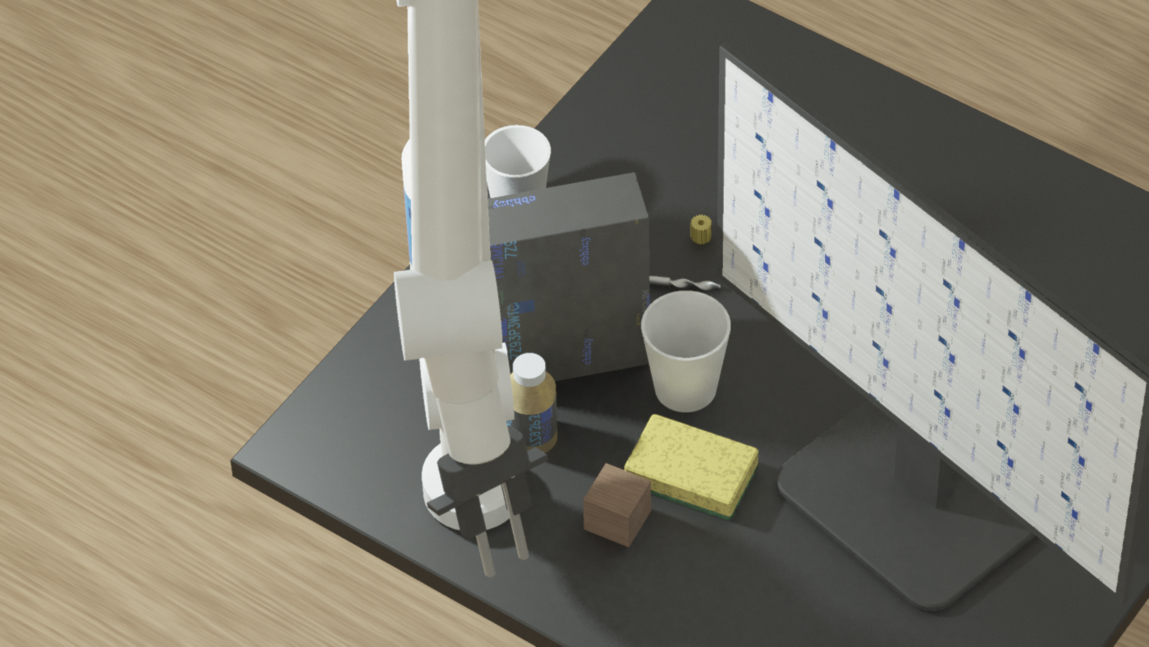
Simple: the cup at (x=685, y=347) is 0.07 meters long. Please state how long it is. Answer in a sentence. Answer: The overall length of the cup at (x=685, y=347) works out to 0.07 meters.
